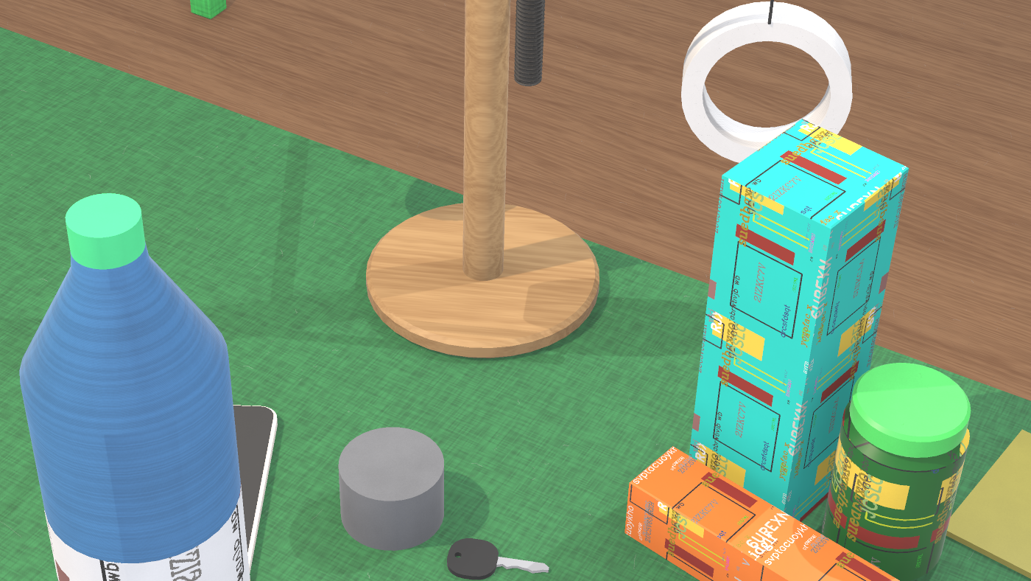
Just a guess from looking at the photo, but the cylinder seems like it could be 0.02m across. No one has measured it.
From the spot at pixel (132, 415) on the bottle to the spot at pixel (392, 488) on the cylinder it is 0.273m.
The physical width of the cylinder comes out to 0.057m.
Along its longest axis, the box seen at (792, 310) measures 0.21m.
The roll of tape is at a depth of 1.062m.
